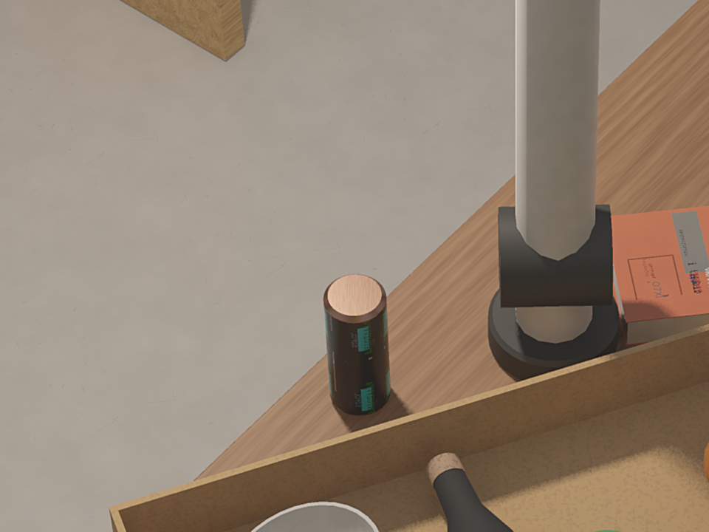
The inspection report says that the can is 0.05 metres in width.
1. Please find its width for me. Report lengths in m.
0.05
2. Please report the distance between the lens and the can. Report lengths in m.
2.47
